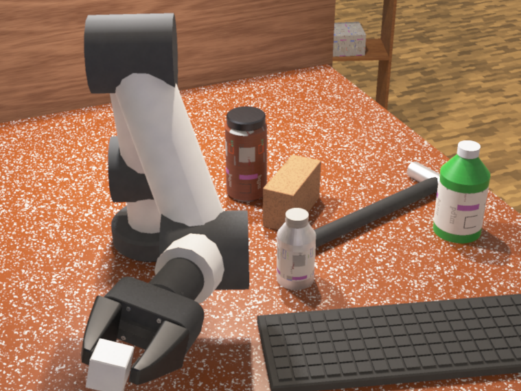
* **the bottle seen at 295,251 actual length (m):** 0.11
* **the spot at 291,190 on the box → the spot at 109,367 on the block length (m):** 0.53
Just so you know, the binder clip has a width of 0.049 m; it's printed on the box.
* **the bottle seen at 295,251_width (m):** 0.05
